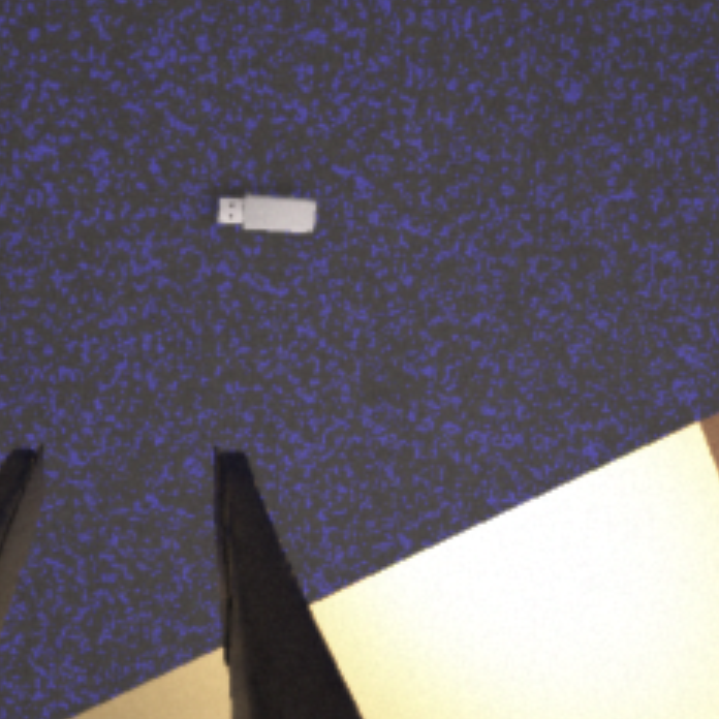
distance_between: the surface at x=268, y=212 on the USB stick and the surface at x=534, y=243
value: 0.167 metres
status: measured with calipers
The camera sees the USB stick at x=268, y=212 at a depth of 0.388 metres.
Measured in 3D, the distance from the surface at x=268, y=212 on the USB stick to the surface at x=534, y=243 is 0.167 metres.
